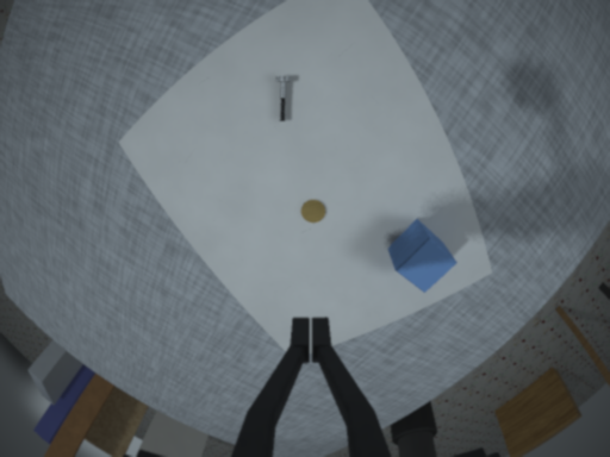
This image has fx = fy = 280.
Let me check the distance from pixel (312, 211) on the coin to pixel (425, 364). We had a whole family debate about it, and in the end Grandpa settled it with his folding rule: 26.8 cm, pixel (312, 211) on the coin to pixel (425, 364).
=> 26.8 cm
